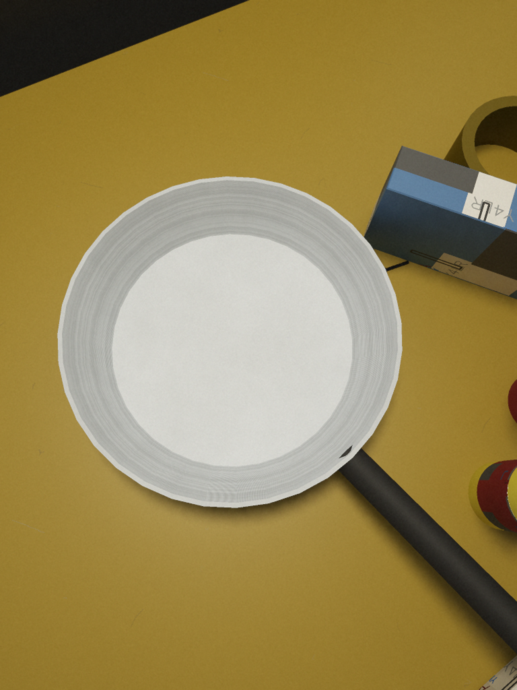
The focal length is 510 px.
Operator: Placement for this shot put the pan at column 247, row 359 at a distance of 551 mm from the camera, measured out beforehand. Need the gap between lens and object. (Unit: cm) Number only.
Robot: 55.1
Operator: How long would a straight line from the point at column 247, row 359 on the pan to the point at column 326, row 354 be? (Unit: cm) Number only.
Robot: 8.5
